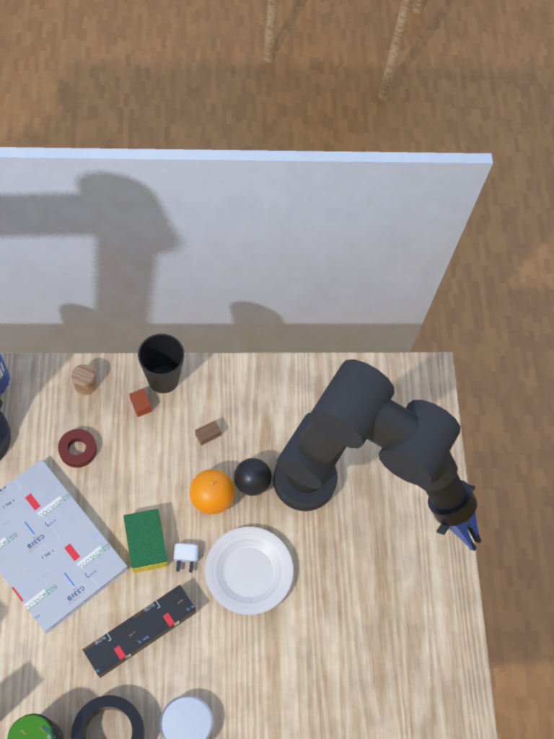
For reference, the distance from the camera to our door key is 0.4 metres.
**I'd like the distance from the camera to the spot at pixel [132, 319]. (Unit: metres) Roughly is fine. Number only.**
2.1

